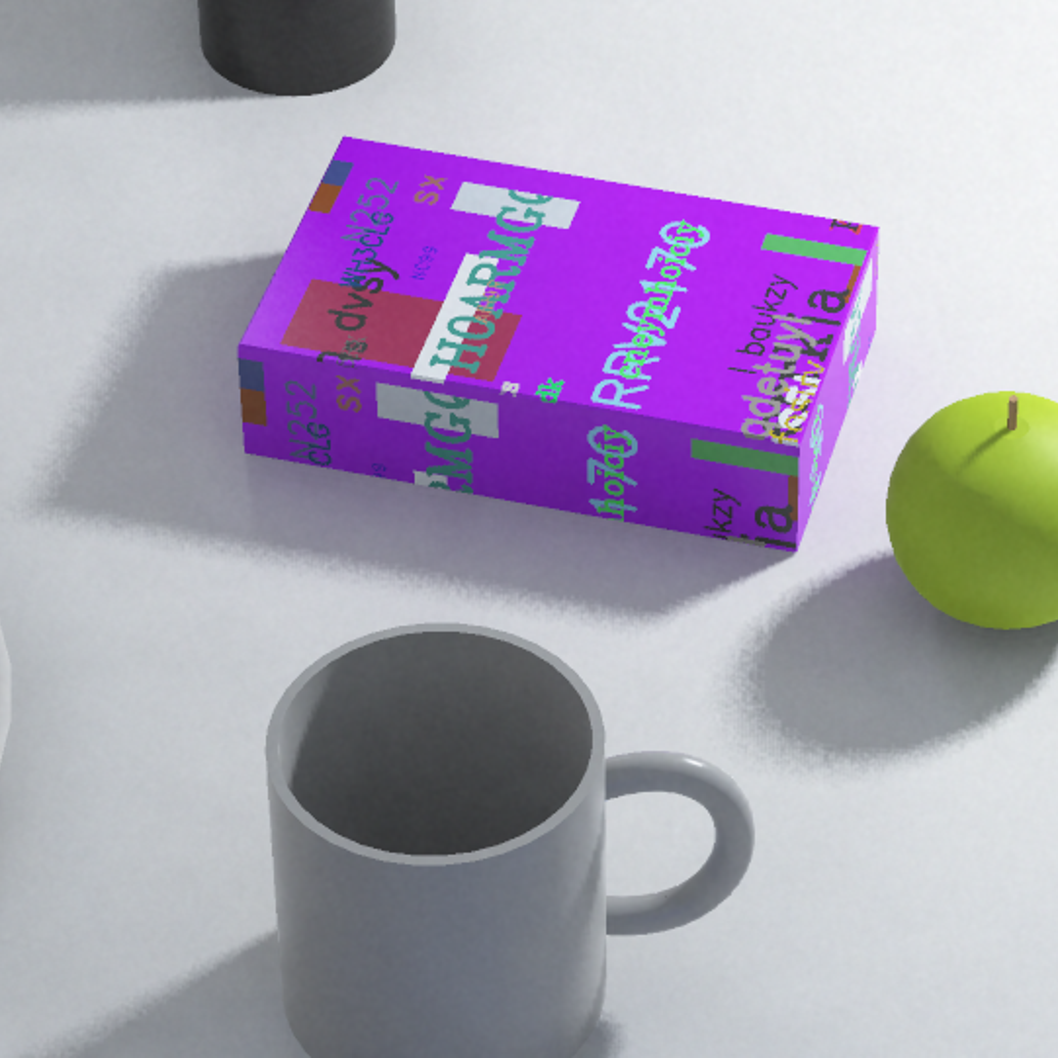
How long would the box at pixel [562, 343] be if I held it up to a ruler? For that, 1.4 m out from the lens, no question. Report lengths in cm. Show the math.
Distance from the camera = 140.0 cm (as stated)
Edges: (268, 287), (853, 392)
Span in the image = √((853 − 268)² + (392 − 287)²) = 594 px
Focal length ≈ 5100 px
True span = distance from the camera × span in the image ÷ focal length = 140.0 × 594 ÷ 5100 = 16.3 cm
